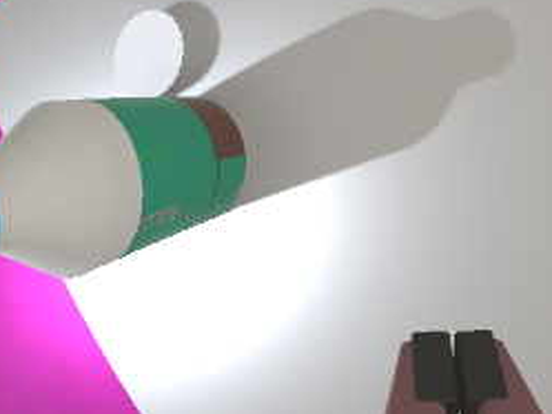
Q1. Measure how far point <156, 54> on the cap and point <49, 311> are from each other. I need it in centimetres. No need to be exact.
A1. Roughly 22 cm

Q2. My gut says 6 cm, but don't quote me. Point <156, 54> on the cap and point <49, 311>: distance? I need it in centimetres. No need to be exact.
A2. Roughly 22 cm

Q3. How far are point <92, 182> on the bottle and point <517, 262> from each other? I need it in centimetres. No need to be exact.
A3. Roughly 19 cm

